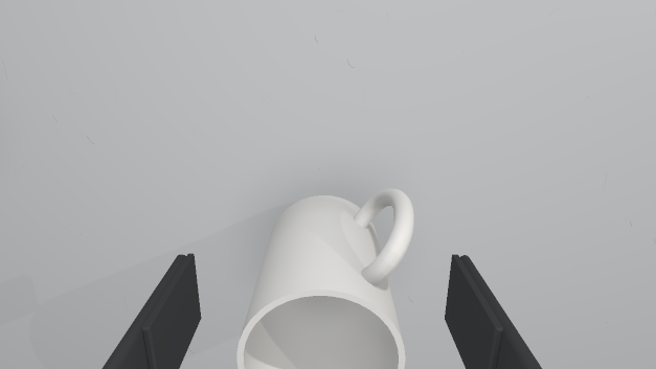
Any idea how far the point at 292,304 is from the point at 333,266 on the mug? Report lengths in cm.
9.5 cm
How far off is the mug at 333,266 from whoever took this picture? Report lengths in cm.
19.7 cm
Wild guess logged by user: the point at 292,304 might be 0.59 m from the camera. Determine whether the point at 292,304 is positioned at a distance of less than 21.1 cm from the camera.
no
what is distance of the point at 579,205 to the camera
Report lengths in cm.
28.7 cm
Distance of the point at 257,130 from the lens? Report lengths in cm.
27.1 cm
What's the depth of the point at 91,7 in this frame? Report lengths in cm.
24.7 cm
